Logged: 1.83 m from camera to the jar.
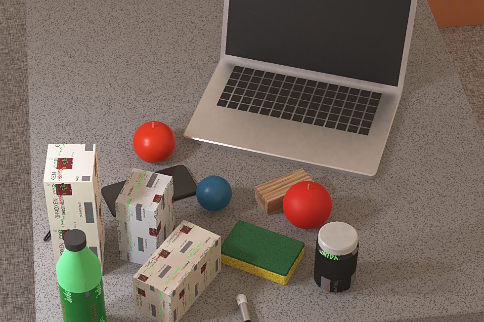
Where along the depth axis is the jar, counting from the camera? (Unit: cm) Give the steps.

Depth = 183.0 cm (from the question)
So the depth is 183.0 cm.
